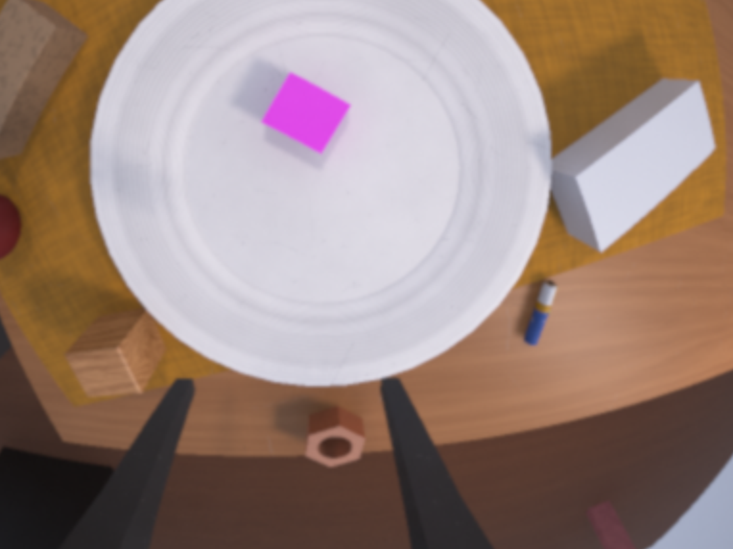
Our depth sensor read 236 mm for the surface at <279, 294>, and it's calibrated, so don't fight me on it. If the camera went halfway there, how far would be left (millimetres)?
118 mm

